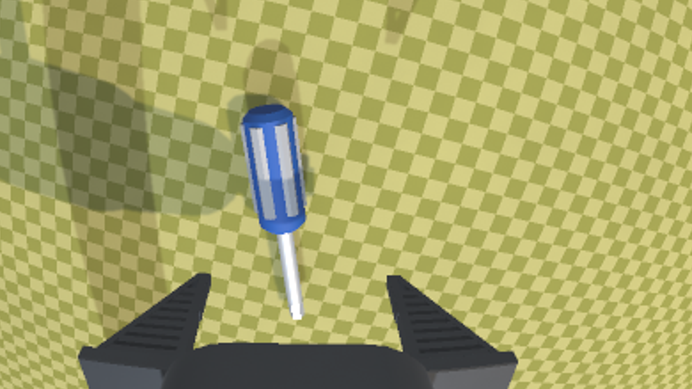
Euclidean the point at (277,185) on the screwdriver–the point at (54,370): 241 mm
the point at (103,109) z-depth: 213 mm
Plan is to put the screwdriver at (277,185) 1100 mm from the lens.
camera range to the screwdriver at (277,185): 208 mm
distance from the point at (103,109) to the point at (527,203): 222 mm
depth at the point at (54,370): 292 mm
